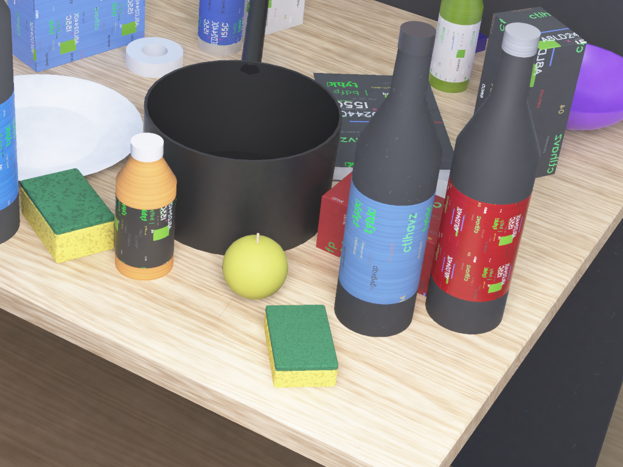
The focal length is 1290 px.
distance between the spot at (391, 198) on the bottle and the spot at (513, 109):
13 cm
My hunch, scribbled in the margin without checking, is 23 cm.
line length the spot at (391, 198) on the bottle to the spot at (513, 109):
13 cm
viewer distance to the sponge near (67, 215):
125 cm
